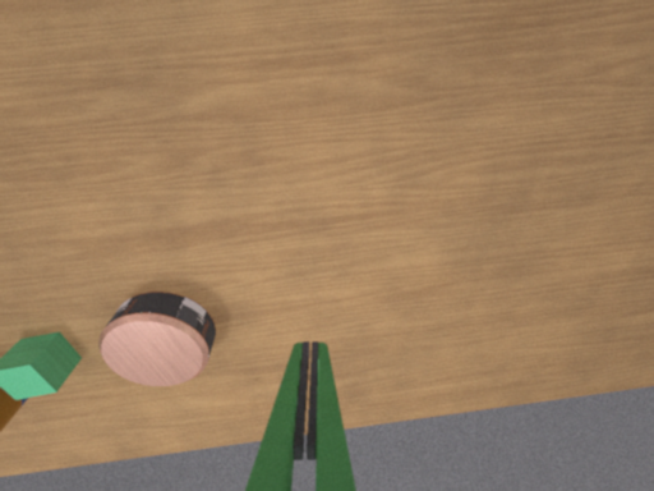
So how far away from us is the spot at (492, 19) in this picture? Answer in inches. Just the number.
7.3
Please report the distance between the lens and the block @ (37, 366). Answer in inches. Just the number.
9.7
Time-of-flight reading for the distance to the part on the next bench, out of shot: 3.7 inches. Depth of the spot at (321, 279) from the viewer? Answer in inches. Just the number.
10.6
